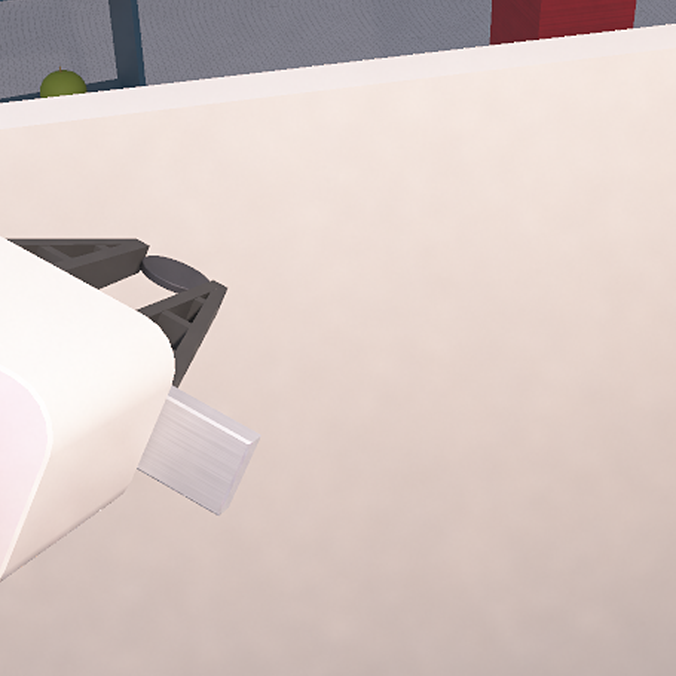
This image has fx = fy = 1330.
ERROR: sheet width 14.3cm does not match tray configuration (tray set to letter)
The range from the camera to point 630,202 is 50.5cm.
